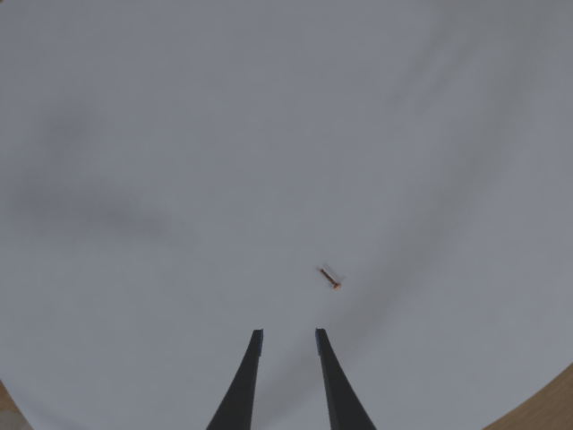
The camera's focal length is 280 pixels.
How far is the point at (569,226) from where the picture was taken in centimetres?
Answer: around 21.9 cm
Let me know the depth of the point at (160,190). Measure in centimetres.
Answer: around 22.9 cm
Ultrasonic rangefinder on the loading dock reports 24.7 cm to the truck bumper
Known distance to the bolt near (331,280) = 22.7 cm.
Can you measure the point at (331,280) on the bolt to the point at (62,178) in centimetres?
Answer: around 30.2 cm
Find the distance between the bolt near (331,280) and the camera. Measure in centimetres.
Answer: 22.7 cm
